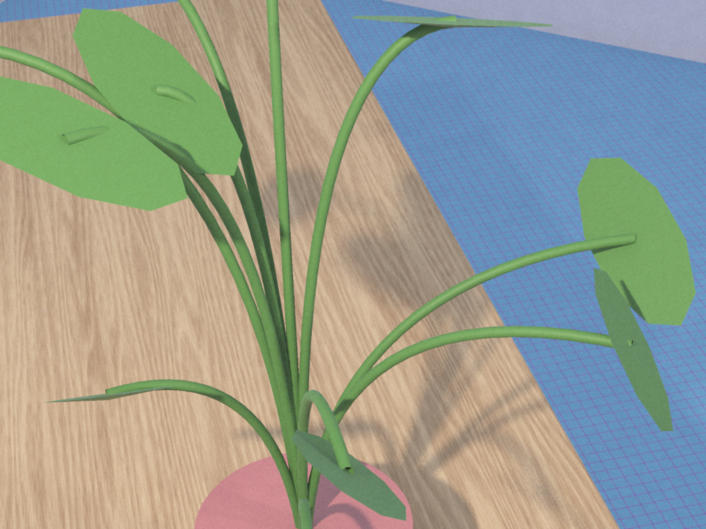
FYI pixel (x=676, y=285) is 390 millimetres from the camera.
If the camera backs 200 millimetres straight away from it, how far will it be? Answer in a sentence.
Going by the figure you gave, it's 590 millimetres.
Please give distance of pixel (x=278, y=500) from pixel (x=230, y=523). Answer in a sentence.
From pixel (x=278, y=500) to pixel (x=230, y=523) it is 19 millimetres.
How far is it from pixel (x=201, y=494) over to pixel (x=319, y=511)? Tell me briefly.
Straight-line distance, pixel (x=201, y=494) to pixel (x=319, y=511): 115 millimetres.
